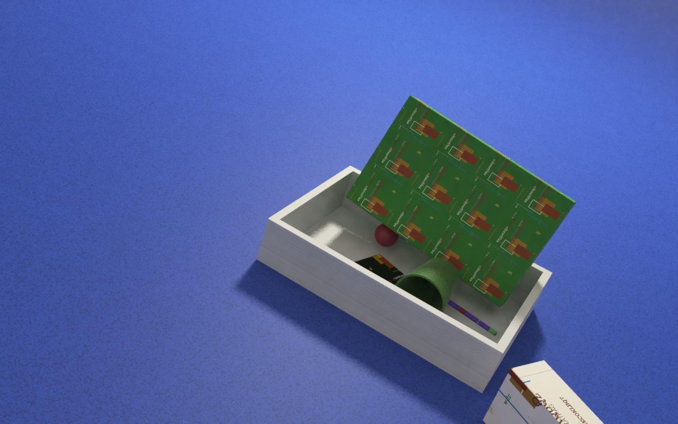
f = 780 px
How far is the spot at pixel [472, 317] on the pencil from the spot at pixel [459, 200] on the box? approx. 0.181 m
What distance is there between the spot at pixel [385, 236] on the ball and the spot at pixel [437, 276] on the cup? approx. 0.169 m
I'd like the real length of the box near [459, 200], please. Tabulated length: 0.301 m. 0.301 m
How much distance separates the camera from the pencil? approx. 1.192 m
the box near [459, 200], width approx. 0.194 m
